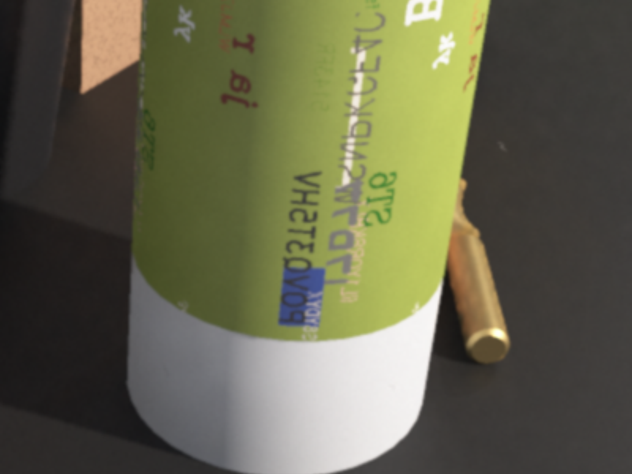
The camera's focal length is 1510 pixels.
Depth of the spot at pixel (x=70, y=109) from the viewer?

about 50.3 cm

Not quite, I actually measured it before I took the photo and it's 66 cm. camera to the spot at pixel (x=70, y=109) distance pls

66 cm

